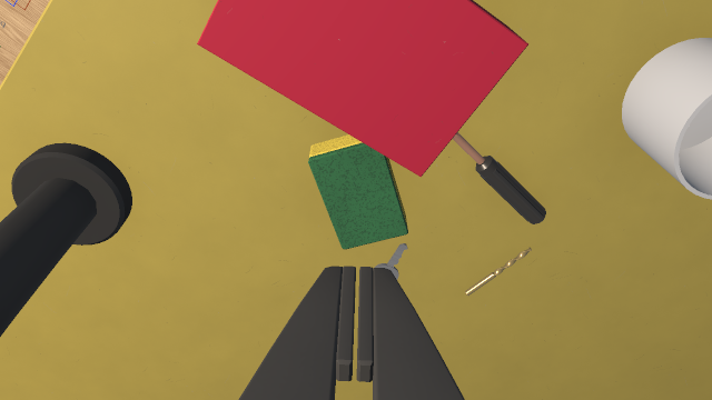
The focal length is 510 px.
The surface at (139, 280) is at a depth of 48.3 cm.
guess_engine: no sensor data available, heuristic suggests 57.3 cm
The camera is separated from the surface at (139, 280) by 48.3 cm.
